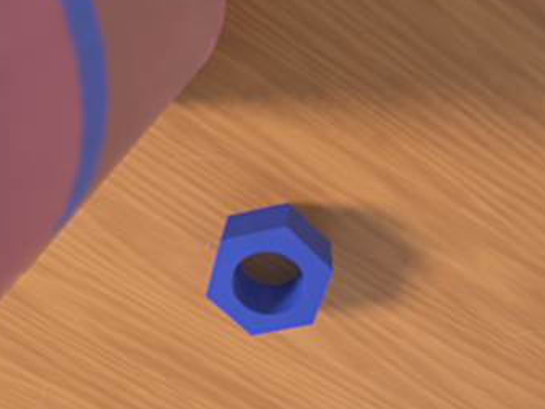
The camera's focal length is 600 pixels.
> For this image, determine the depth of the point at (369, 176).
Its depth is about 17.1 cm.
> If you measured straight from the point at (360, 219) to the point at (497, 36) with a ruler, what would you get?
approx 6 cm
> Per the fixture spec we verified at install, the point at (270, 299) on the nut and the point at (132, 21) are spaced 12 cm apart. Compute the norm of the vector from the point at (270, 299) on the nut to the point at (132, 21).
I get 12 cm.
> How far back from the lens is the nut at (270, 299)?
The camera is 18.2 cm from the nut at (270, 299).
